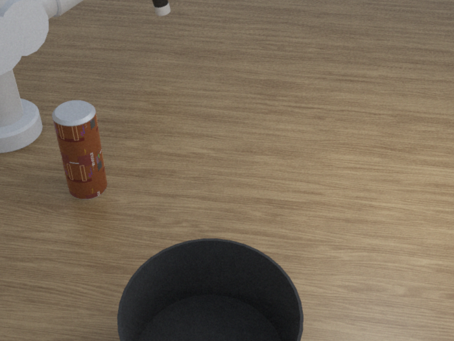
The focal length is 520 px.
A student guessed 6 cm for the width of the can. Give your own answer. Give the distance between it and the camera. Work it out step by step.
Actual size ≈ 5.2 cm
Endpoints: (60, 154), (100, 145)
Apparent size = √((100 - 60)² + (154 - 145)²) = 41 px
Distance from the camera = focal length × actual size / apparent size = 520 × 5.2 / 41 = 66.0 cm
